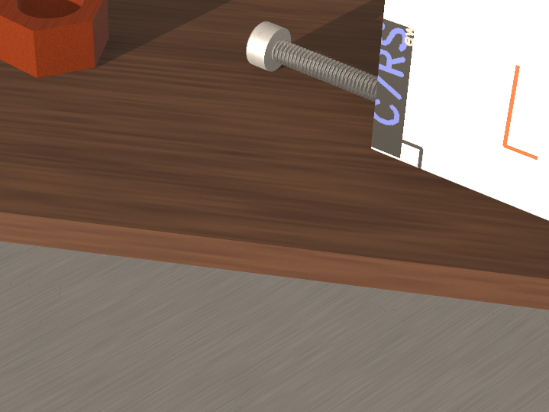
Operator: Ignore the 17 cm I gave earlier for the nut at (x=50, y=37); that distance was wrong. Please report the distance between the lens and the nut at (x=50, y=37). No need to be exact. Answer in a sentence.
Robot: Measured from the camera, the nut at (x=50, y=37) is 32 cm away.
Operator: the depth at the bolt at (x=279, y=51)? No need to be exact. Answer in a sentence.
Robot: The range from the camera to the bolt at (x=279, y=51) is 33 cm.
